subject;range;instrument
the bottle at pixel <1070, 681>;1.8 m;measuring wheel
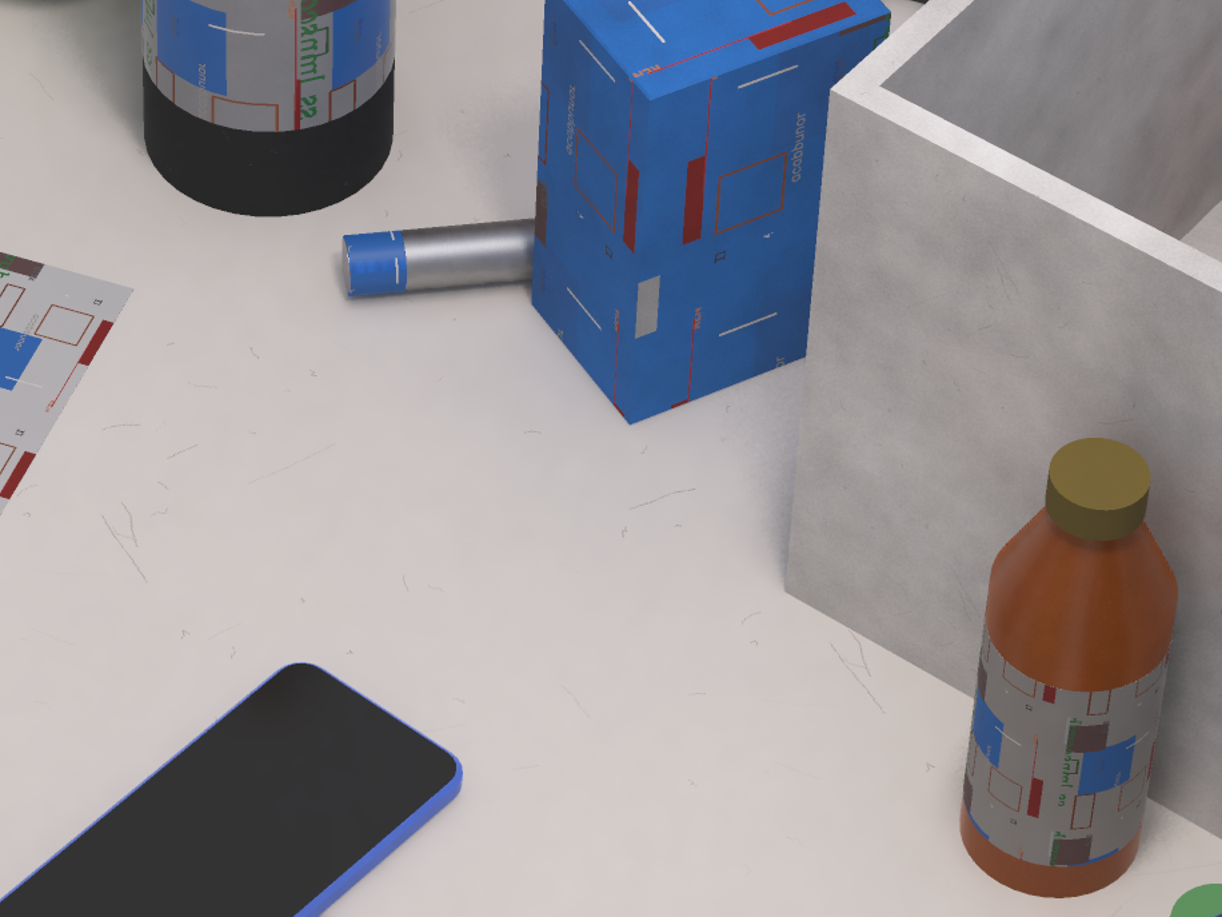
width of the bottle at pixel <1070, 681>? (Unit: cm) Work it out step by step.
Depth ≈ 180.0 cm (as stated)
Endpoints: (981, 653), (1163, 680)
Apparent span = √((1163 - 981)² + (680 - 653)²) = 184 px
Focal length ≈ 5900 px
True span = depth · apparent span / focal length = 180.0 · 184 / 5900 = 5.6 cm
